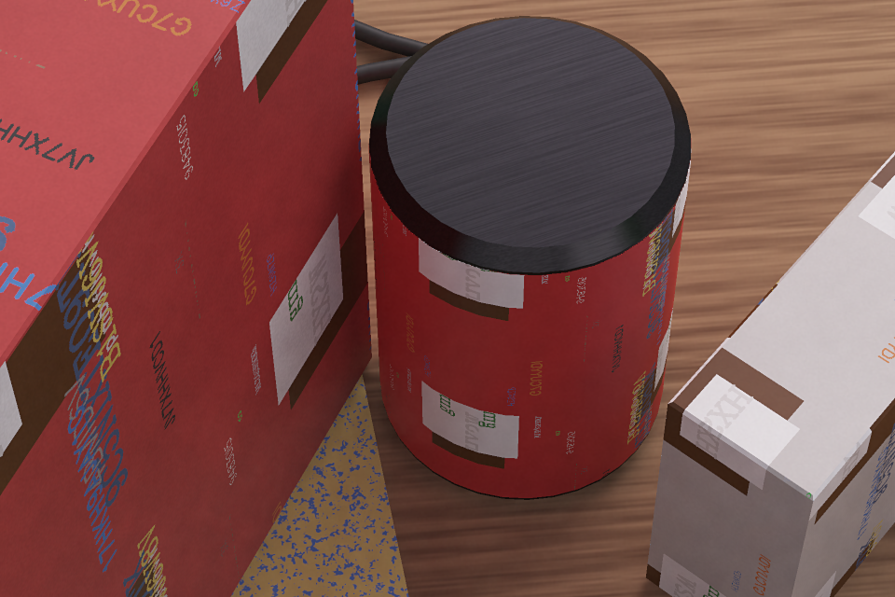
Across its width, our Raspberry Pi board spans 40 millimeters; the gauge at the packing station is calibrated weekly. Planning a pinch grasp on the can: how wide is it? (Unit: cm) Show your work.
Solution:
Depth ≈ 61.4 cm
Edges: (374, 257), (678, 257)
Span in the image = 678 − 374 = 304 px
Focal length ≈ 2600 px
Physical span = depth × span in the image ÷ focal length = 61.4 × 304 ÷ 2600 = 7.2 cm
